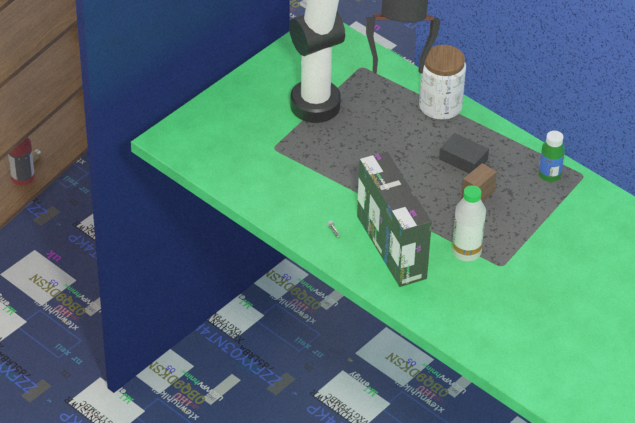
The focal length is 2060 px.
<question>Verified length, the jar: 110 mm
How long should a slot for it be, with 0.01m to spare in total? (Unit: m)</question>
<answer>0.12m.</answer>
